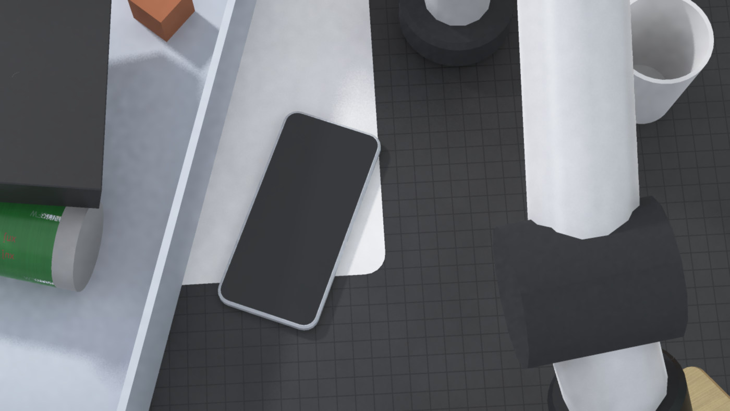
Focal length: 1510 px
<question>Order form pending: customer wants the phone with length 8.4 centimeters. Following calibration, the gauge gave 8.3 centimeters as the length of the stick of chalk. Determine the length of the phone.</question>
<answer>15.2 centimeters.</answer>
